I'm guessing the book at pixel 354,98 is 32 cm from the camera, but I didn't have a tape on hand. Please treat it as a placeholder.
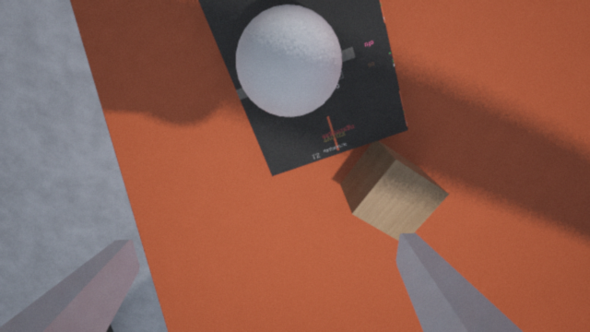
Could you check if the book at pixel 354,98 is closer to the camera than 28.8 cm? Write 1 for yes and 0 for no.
1
